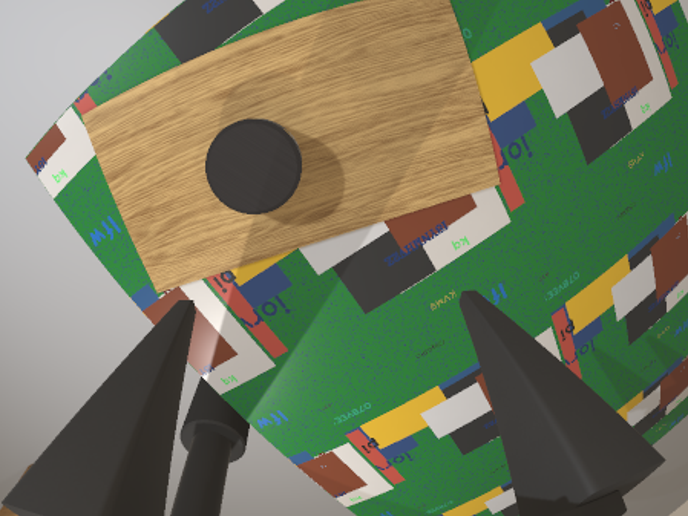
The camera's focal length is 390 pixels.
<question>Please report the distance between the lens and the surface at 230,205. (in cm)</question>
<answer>approx. 33.1 centimetres</answer>
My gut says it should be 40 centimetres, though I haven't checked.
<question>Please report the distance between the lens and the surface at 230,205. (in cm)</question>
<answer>approx. 33.1 centimetres</answer>
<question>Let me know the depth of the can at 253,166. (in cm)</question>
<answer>approx. 31.9 centimetres</answer>
